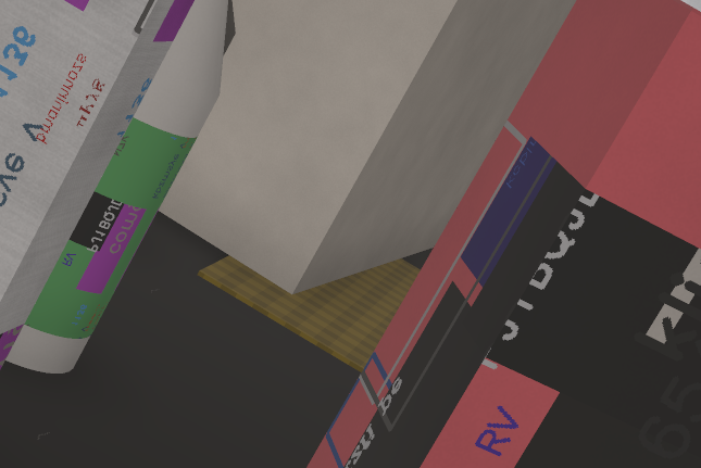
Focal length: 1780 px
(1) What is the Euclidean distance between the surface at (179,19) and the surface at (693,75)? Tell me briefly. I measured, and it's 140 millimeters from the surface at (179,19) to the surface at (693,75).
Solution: You said it's 140 millimeters.
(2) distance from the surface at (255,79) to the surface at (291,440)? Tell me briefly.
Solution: 191 millimeters
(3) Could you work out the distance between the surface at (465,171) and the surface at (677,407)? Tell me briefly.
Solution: 581 millimeters
